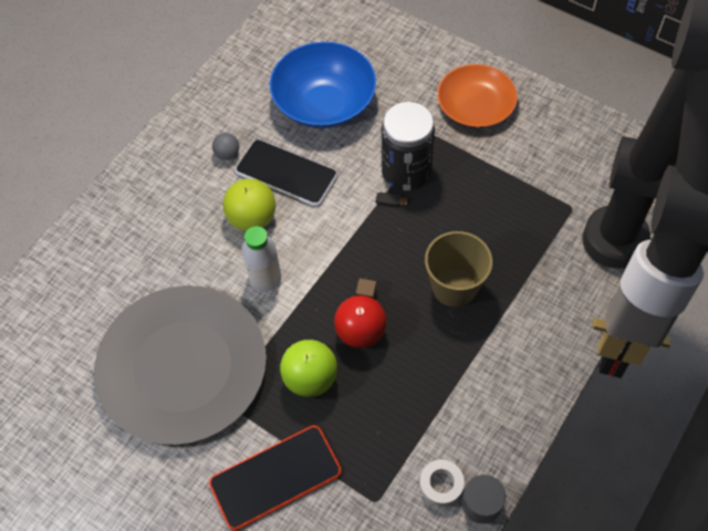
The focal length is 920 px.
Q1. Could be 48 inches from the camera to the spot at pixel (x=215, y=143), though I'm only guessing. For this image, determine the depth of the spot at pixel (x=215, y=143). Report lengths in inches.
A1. 56 inches

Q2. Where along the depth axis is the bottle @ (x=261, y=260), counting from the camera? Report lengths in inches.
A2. 49.7 inches

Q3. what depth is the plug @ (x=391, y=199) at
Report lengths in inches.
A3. 55.1 inches

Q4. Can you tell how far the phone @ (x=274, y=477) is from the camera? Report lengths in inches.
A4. 47 inches

